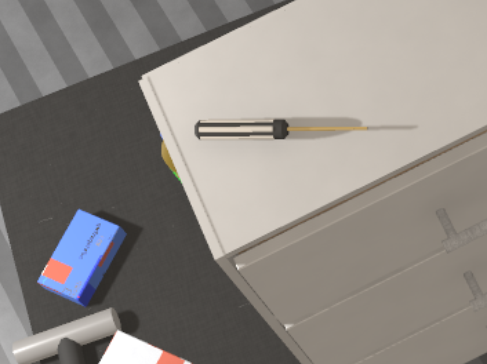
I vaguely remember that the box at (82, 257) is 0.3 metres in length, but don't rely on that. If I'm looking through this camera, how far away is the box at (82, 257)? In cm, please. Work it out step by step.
Physical size ≈ 9.1 cm
Opposite edges: (61, 295), (103, 219)
Size in the image = sqrt((103 - 61)^2 + (295 - 219)^2) = 87 px
Focal length ≈ 1670 px
Depth = focal length * physical size / size in the image = 1670 * 9.1 / 87 = 174.7 cm
